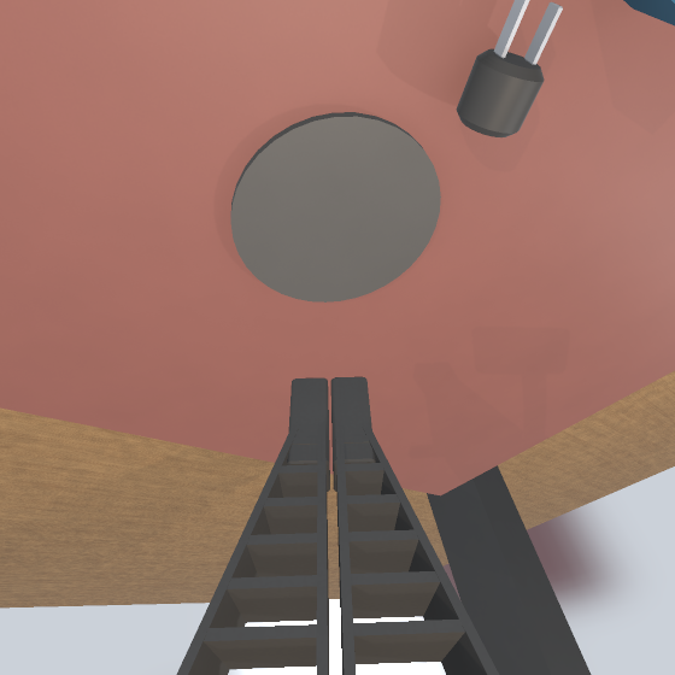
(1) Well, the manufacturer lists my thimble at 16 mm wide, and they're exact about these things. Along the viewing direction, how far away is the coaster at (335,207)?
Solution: roughly 194 mm
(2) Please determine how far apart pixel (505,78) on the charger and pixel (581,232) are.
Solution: roughly 122 mm
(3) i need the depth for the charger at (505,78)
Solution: roughly 147 mm
